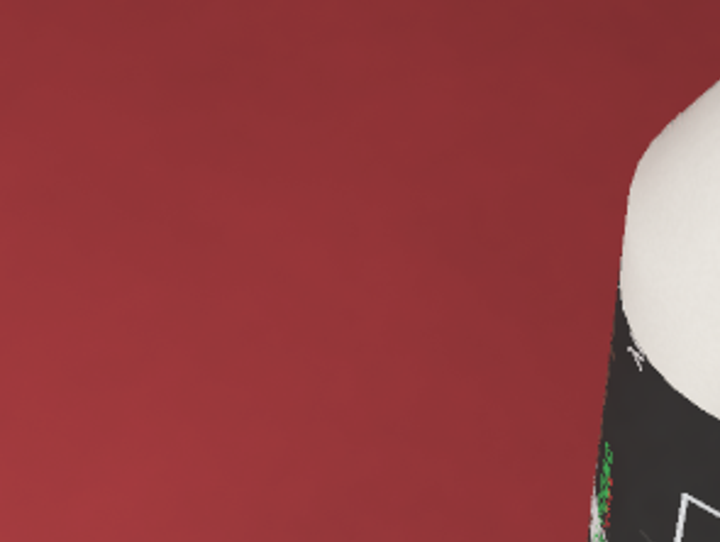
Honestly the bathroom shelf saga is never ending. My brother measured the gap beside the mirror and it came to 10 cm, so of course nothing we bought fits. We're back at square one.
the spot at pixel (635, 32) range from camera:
79 cm
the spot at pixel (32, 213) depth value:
74 cm
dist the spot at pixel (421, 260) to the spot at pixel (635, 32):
12 cm
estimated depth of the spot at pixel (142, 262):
72 cm
